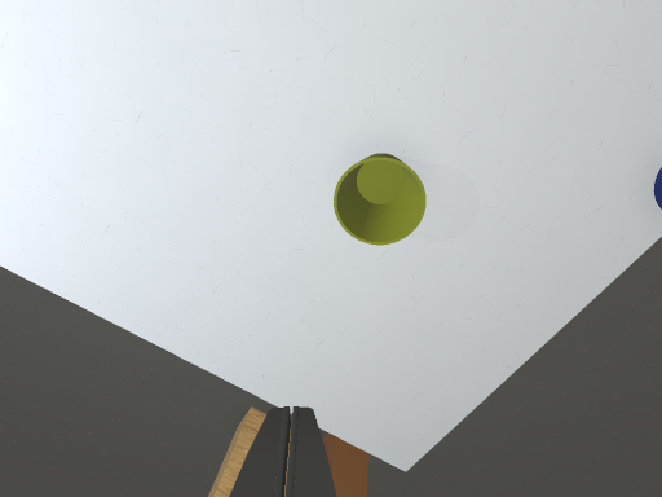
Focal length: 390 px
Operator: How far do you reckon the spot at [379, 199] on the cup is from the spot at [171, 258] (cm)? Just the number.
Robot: 29
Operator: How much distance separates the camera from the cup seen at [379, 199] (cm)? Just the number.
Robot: 44
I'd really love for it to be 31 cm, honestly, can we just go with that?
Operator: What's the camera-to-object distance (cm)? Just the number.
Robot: 44
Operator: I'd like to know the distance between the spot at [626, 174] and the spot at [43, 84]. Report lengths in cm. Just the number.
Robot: 65
